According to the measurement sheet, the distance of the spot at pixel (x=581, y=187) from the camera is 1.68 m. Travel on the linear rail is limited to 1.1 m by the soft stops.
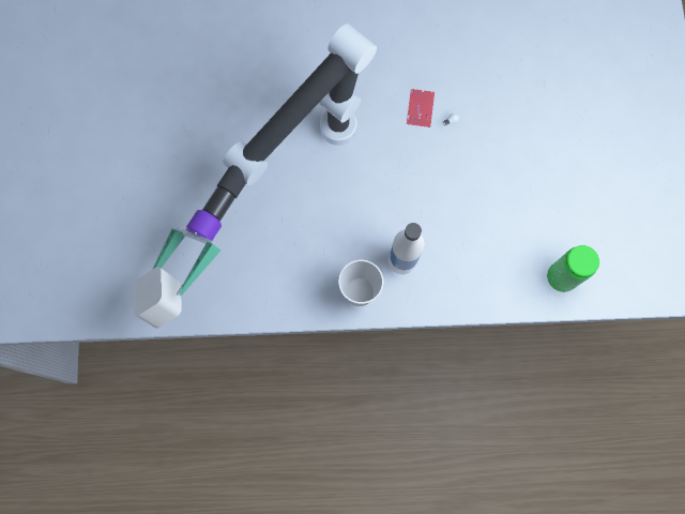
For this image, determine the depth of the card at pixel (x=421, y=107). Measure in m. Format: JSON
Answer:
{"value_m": 1.72}
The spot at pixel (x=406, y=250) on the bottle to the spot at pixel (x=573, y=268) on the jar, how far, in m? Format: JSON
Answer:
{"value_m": 0.32}
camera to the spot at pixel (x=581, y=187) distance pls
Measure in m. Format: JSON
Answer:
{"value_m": 1.68}
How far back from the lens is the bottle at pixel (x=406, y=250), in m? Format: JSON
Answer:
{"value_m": 1.47}
